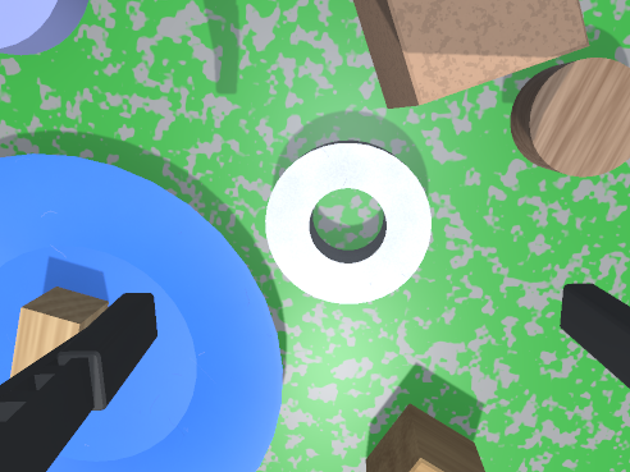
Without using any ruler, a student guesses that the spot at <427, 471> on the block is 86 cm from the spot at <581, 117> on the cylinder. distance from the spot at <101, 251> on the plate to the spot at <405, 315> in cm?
About 14.4 cm apart.
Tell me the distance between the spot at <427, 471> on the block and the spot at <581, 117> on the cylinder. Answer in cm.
My estimate is 15.4 cm.
